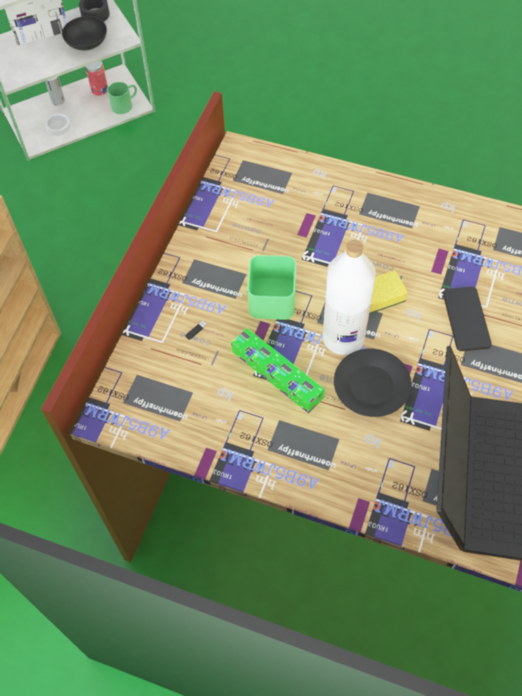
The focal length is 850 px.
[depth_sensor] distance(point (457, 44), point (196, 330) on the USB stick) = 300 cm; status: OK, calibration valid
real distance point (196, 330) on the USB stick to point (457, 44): 300 cm
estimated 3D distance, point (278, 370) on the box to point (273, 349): 6 cm
